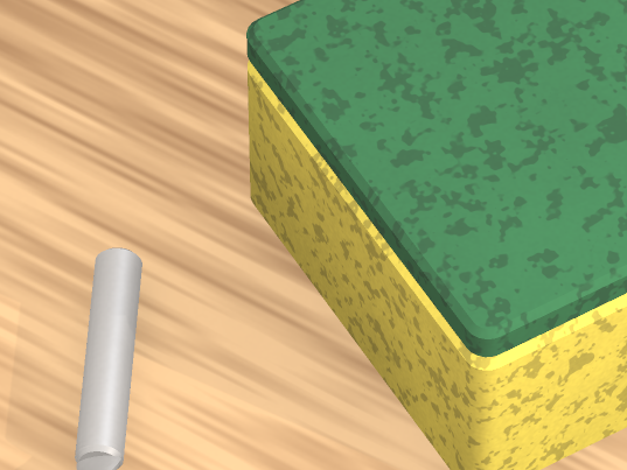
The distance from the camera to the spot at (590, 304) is 679 mm.
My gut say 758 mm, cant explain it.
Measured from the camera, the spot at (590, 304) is 679 mm away.
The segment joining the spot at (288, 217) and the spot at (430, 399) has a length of 39 mm.
